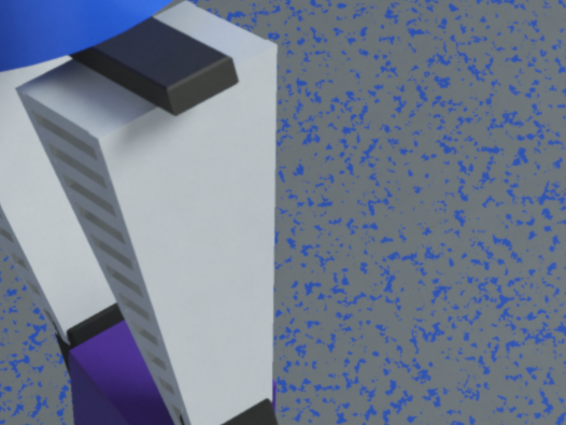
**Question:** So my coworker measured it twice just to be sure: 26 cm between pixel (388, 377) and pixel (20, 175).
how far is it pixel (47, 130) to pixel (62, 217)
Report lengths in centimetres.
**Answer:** 7.5 cm.

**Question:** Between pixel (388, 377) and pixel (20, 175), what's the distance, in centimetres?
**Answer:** 26 cm.

